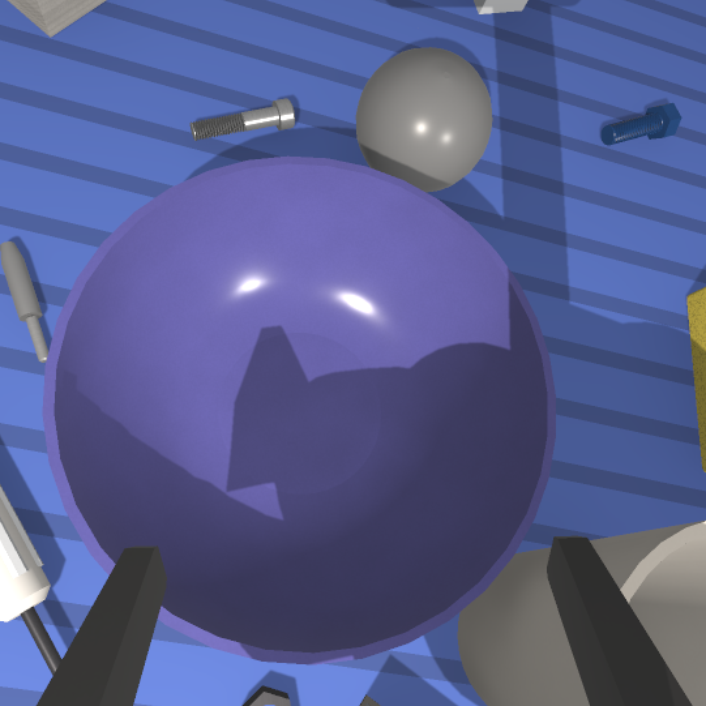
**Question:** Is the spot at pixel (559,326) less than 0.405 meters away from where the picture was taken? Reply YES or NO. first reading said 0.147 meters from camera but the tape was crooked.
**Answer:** YES.

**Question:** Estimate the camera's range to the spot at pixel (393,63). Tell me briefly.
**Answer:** Close to 0.232 meters.

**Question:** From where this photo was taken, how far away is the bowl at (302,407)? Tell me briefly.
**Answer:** Around 0.233 meters.

